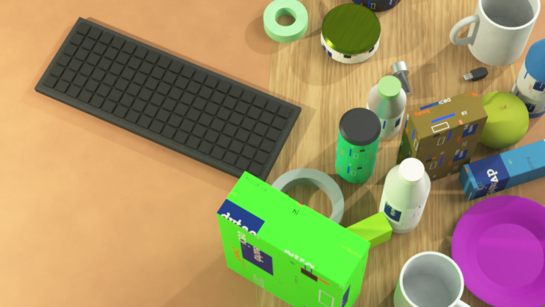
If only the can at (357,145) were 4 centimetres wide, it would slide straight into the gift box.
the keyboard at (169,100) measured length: 36 centimetres.
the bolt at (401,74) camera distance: 141 centimetres.
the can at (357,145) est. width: 5 centimetres.
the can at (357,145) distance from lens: 124 centimetres.
